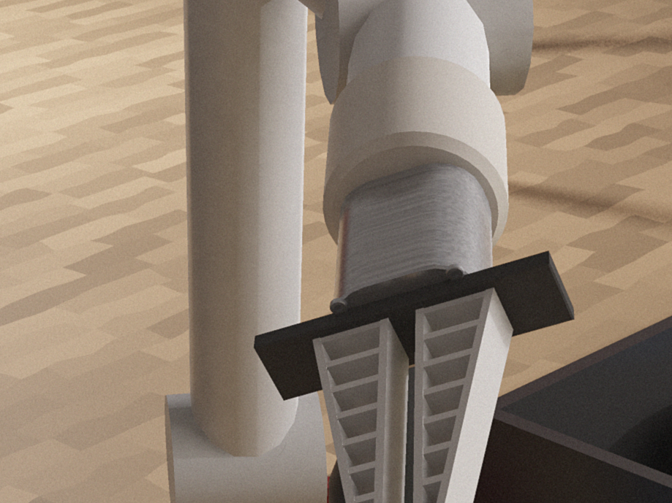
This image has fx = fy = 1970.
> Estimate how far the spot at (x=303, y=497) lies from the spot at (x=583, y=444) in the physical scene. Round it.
Just about 0.2 metres.
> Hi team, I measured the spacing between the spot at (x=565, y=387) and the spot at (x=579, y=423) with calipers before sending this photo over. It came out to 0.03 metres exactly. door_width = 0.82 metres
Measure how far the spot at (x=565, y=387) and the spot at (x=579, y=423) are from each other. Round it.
You said it's 0.03 metres.
